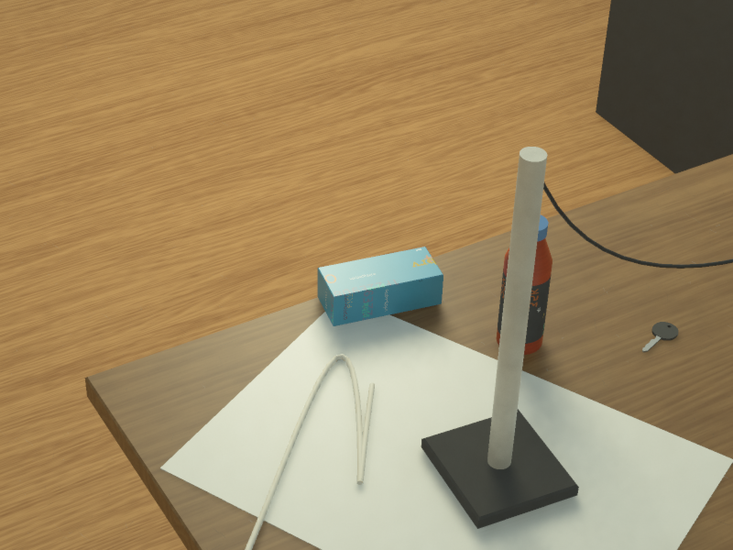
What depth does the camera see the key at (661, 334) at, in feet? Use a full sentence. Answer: The key at (661, 334) has a depth from the camera of 5.3 feet.
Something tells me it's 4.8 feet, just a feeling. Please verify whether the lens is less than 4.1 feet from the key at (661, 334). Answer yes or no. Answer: no
